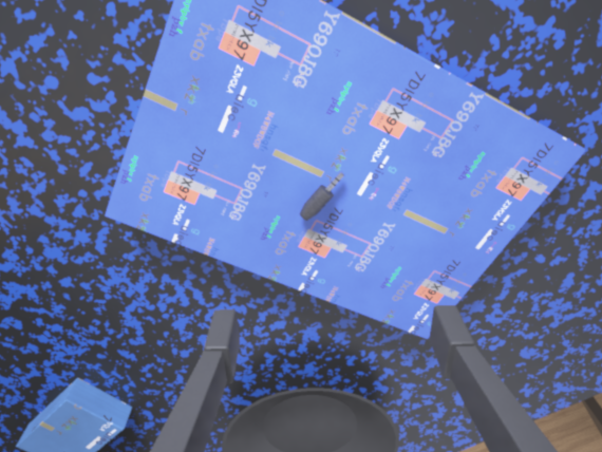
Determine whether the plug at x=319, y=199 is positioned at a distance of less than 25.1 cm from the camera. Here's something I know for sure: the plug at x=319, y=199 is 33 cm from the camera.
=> No
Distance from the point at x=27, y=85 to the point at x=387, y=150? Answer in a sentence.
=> I get 27.4 cm.
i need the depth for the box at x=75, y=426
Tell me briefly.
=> 46.9 cm from the camera.
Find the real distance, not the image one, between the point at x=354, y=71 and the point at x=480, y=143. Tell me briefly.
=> 11.1 cm
